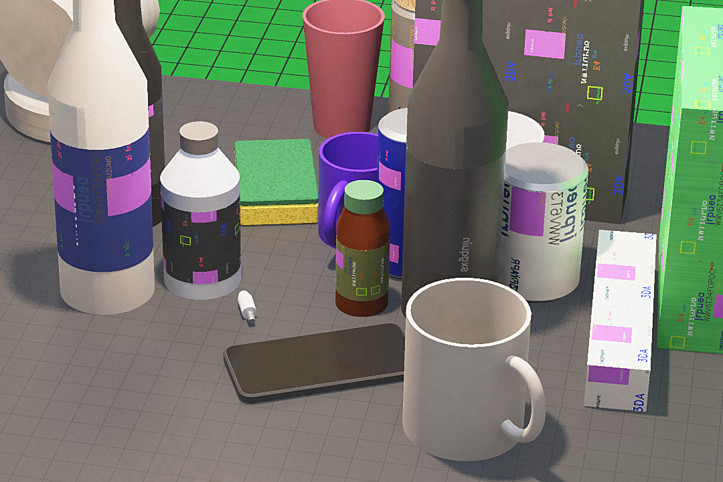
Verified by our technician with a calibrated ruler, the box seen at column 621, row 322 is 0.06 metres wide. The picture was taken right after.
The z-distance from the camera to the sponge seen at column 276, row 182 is 2.5 metres.
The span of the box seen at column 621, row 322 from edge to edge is 0.06 metres.
